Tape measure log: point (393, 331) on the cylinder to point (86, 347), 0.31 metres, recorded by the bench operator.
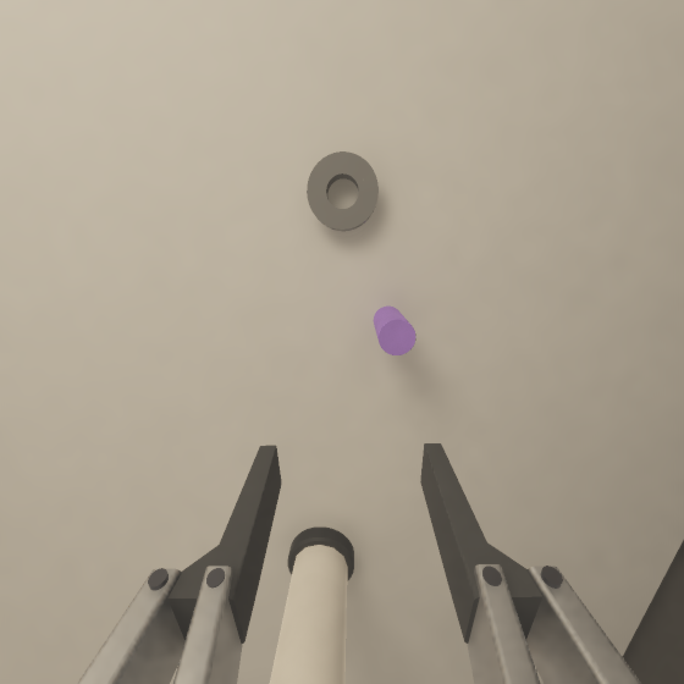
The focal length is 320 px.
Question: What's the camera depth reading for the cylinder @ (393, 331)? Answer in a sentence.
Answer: The camera is separated from the cylinder @ (393, 331) by 0.23 metres.

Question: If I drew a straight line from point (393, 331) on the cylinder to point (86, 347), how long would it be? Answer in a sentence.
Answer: The straight-line distance between point (393, 331) on the cylinder and point (86, 347) is 0.31 metres.

